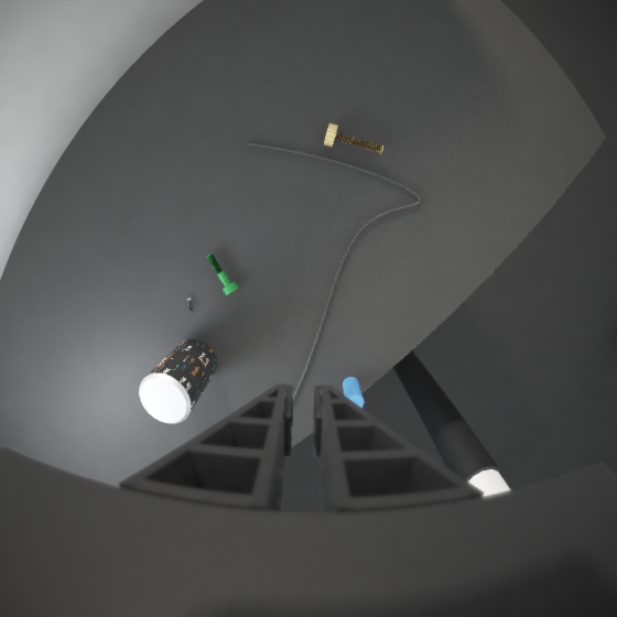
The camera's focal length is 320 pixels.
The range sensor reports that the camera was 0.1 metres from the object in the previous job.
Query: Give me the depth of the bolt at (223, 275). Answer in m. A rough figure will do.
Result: 0.4 metres
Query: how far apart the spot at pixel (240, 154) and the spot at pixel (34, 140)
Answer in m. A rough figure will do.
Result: 0.41 metres
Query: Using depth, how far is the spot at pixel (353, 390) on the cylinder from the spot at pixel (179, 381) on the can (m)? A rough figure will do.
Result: 0.22 metres
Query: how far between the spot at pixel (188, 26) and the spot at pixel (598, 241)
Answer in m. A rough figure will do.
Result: 1.81 metres
